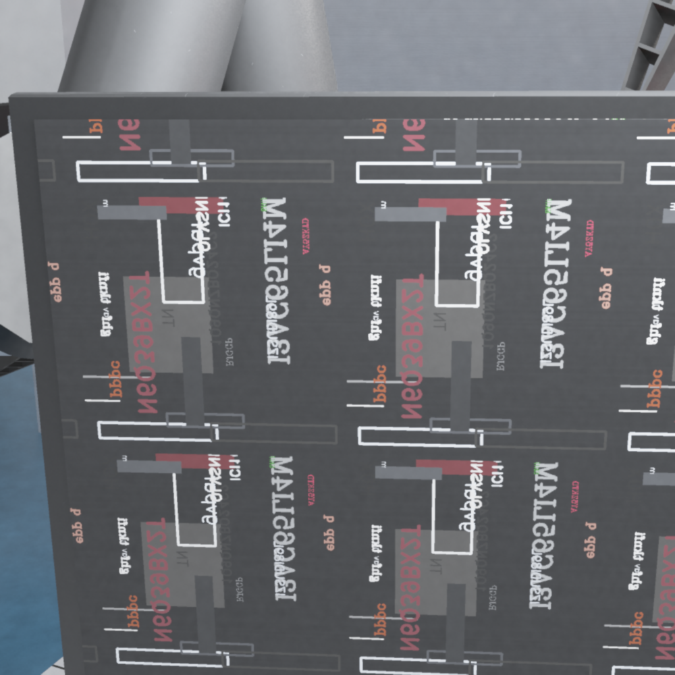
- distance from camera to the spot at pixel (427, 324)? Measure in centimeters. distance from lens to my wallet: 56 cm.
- 44.9 cm.
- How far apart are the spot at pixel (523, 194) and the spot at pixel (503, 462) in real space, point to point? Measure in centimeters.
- 10.5 cm.
